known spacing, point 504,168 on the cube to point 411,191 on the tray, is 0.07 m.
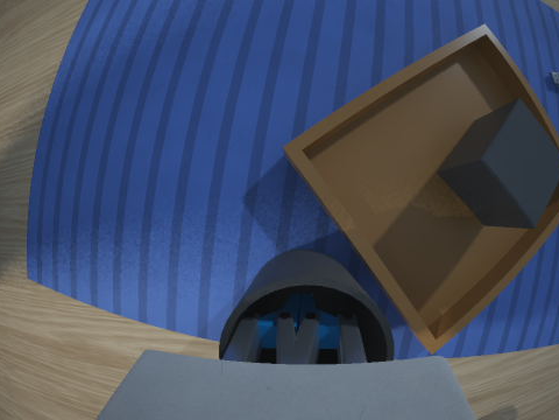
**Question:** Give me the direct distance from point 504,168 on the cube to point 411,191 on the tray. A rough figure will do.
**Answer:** 0.07 m.

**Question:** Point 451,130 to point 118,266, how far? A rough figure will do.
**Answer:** Approximately 0.28 m.

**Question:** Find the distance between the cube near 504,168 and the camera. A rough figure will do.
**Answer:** Approximately 0.12 m.

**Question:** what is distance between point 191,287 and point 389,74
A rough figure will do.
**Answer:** Approximately 0.22 m.

